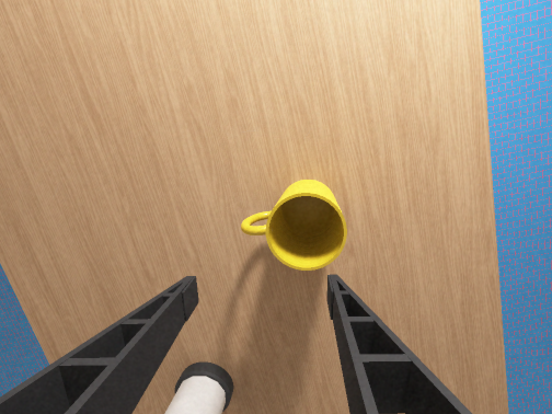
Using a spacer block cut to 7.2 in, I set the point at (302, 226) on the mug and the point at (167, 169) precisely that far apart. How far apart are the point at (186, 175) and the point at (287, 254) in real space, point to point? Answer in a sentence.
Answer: A straight line from the point at (186, 175) to the point at (287, 254) would be 6.7 in long.
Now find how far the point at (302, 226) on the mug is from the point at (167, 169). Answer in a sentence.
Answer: In the real scene, the point at (302, 226) on the mug and the point at (167, 169) are separated by 7.2 in, point to point.
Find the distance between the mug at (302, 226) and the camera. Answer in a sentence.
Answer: The distance from the camera to the mug at (302, 226) is 12.8 in.
